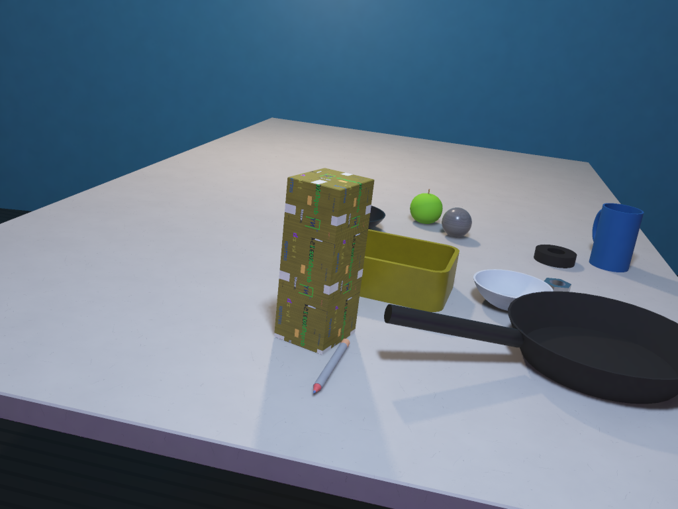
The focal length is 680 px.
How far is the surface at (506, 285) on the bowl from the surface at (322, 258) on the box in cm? Around 39.5 cm.
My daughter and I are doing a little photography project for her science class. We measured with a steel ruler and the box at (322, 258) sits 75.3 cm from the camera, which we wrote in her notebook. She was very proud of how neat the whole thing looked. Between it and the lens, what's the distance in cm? 75.3 cm.
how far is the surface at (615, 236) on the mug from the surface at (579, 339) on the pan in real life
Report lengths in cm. Around 35.6 cm.
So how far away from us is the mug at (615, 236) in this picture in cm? Around 117.8 cm.
